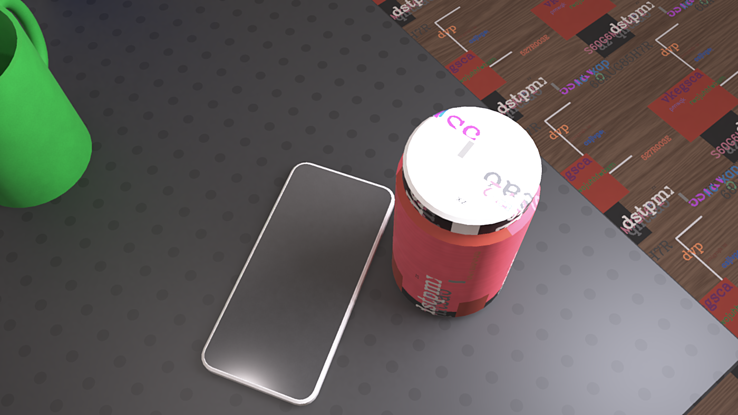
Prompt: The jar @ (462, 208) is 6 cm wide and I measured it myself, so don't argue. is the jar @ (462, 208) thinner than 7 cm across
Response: yep

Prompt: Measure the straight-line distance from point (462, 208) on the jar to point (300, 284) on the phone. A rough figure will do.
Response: 13 cm

